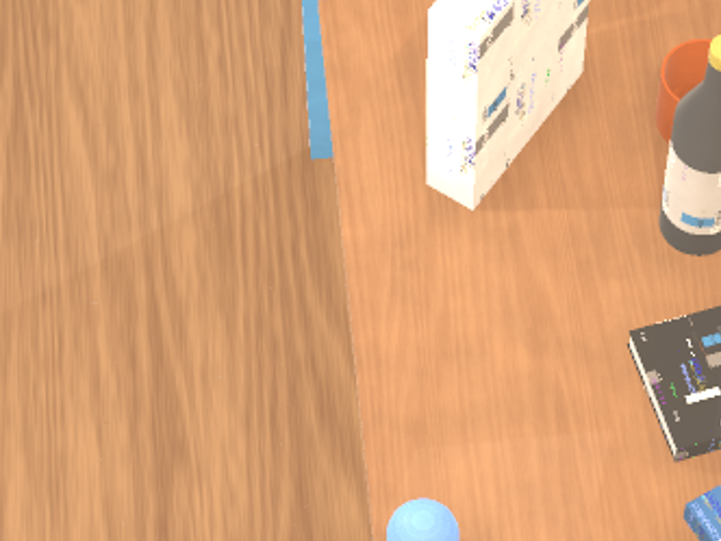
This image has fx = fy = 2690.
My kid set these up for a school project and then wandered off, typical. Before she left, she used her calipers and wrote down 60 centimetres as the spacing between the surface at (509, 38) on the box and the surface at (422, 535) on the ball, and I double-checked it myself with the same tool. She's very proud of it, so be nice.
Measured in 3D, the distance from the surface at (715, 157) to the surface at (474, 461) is 47 centimetres.
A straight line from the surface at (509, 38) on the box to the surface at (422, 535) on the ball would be 60 centimetres long.
